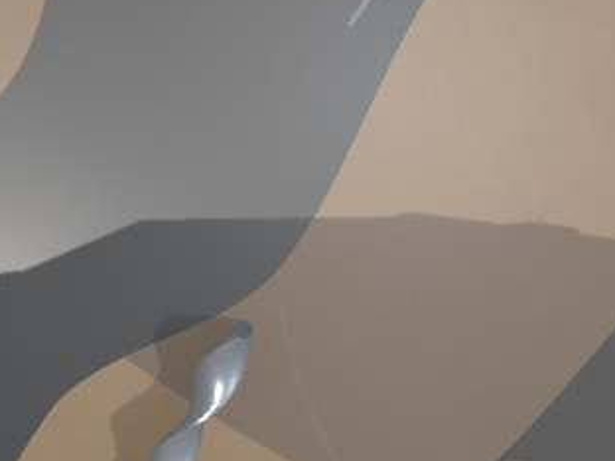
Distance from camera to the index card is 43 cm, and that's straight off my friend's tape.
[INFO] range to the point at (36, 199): 12 cm
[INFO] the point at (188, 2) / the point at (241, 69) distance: 1 cm
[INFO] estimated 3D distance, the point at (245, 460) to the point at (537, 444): 4 cm
